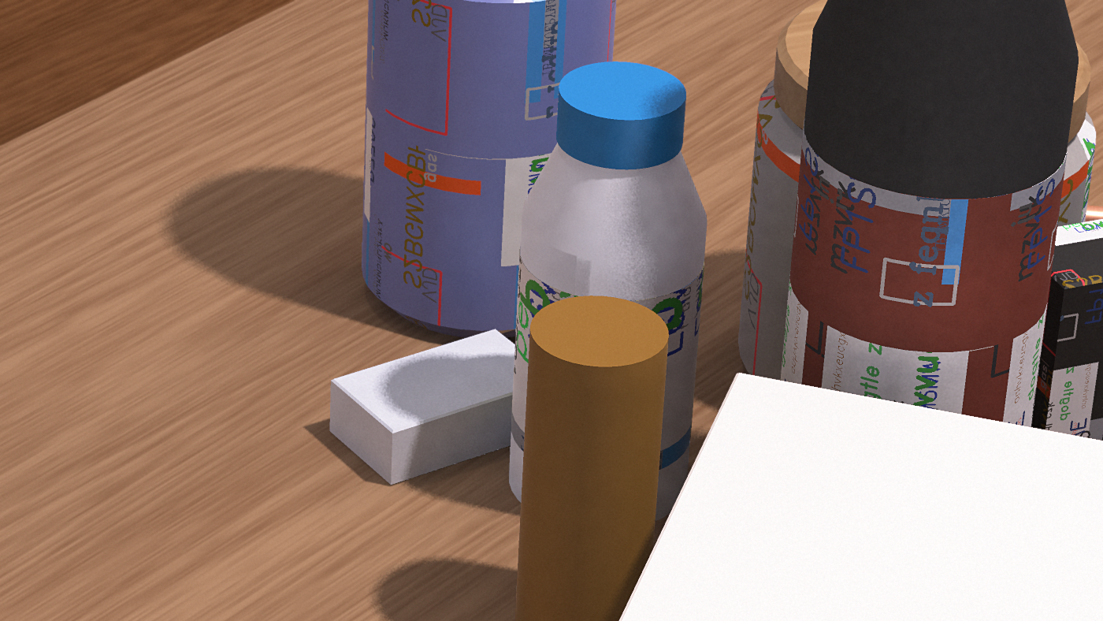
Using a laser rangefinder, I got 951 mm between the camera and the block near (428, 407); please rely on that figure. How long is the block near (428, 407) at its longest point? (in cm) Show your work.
Distance = 95.1 cm (from the question)
Endpoints: (339, 439), (512, 385)
Span in the image = √((512 - 339)² + (439 - 385)²) = 181 px
Focal length ≈ 3800 px
Actual span = distance × span in the image / focal length = 95.1 × 181 / 3800 = 4.5 cm
